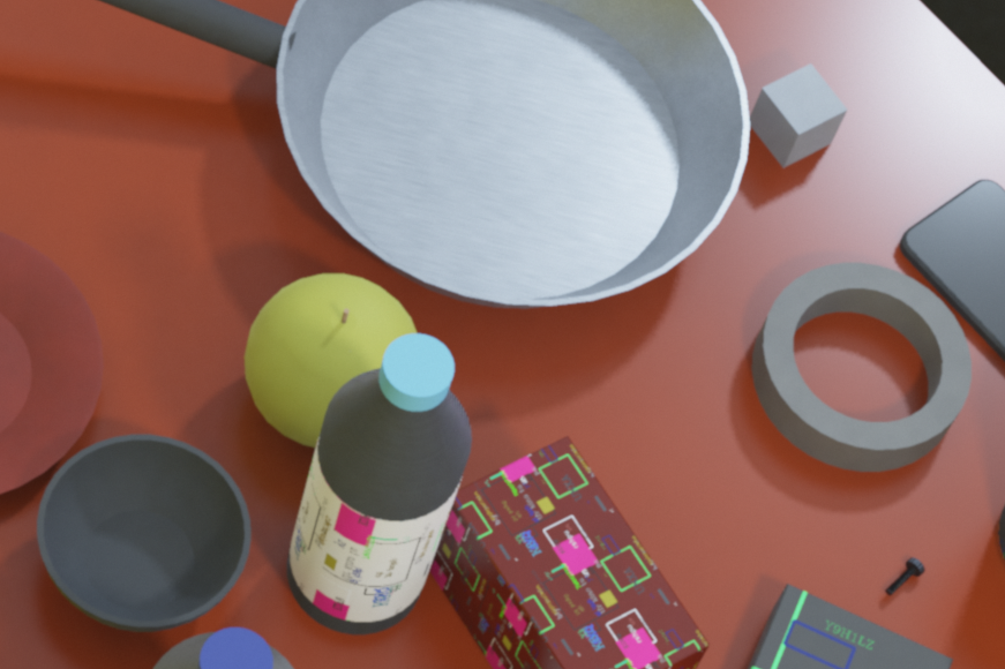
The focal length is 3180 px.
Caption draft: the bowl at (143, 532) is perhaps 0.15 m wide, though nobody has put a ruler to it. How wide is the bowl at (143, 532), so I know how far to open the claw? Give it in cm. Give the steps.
Depth ~ 146.6 cm
Opposite edges: (70, 459), (216, 605)
Size in pixels = sqrt((216 - 70)**2 + (605 - 459)**2) = 206 px
Actual size = depth * size in pixels / focal length = 146.6 * 206 / 3180 = 9.5 cm
